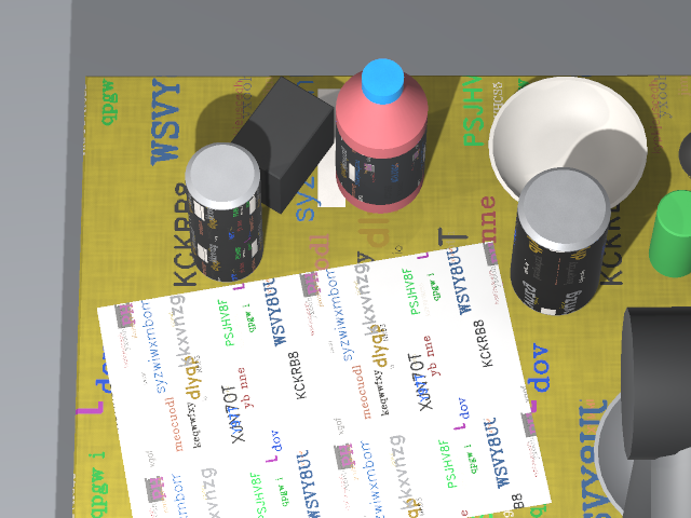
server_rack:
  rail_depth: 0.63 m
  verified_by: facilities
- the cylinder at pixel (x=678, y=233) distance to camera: 2.49 m
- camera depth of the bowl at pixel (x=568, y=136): 2.6 m
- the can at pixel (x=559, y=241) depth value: 2.43 m
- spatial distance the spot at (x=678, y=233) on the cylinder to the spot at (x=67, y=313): 1 m
